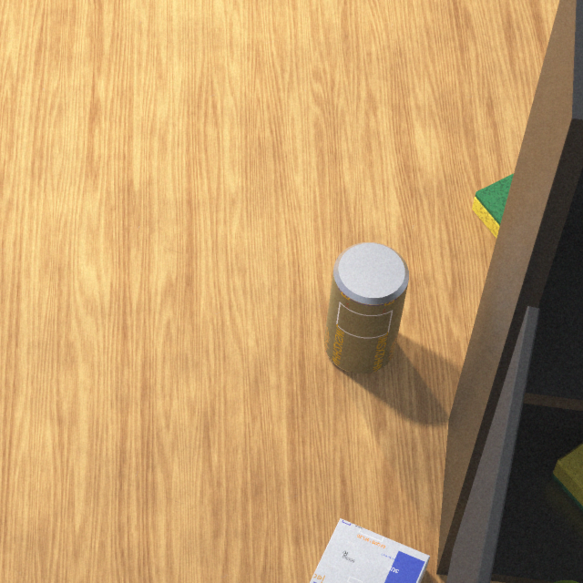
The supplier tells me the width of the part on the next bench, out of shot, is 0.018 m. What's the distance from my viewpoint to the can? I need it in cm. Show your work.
True size ≈ 6.4 cm
Endpoints: (329, 302), (401, 313)
Size in the image = √((401 − 329)² + (313 − 302)²) = 73 px
Focal length ≈ 1680 px
Distance = focal length × true size / size in the image = 1680 × 6.4 / 73 = 147.3 cm
